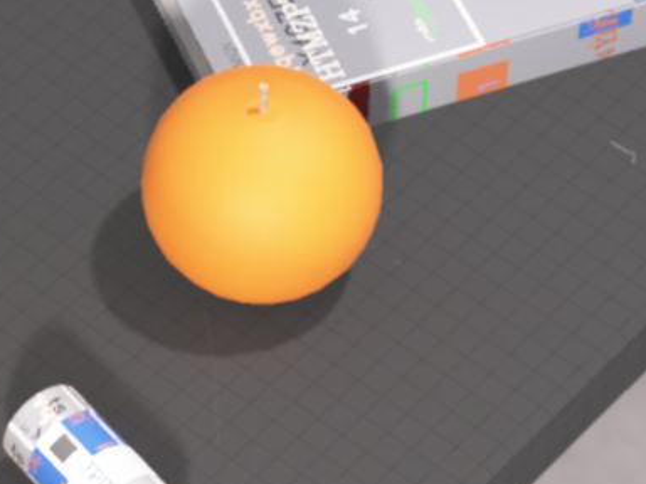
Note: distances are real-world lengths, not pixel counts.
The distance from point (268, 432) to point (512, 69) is 154 mm.
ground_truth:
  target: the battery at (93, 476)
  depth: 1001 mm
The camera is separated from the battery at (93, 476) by 1001 mm.
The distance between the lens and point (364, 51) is 1110 mm.
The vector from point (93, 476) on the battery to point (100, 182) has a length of 130 mm.
